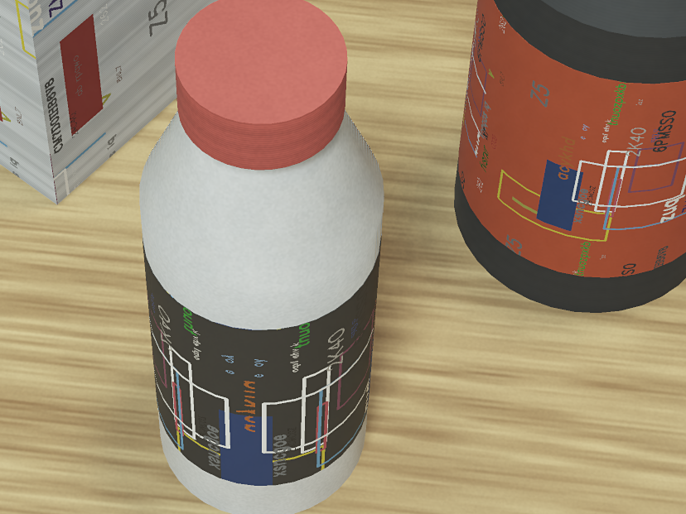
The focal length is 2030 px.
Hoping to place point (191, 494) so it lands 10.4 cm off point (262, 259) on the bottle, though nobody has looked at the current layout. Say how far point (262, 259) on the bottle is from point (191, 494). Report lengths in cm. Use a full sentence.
The vector from point (262, 259) on the bottle to point (191, 494) has a length of 9.8 cm.
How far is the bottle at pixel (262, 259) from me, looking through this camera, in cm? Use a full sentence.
Relative to the camera, the bottle at pixel (262, 259) sits at a depth of 36.8 cm.
